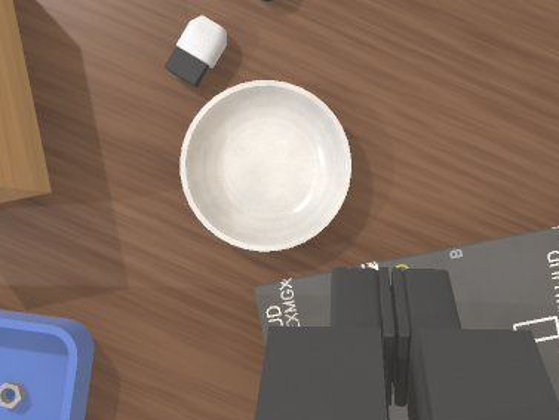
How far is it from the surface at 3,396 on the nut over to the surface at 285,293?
~0.168 m

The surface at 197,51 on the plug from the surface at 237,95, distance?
It comes to 0.032 m.

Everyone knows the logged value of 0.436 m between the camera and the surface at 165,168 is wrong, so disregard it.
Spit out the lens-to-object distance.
Estimated at 0.443 m.

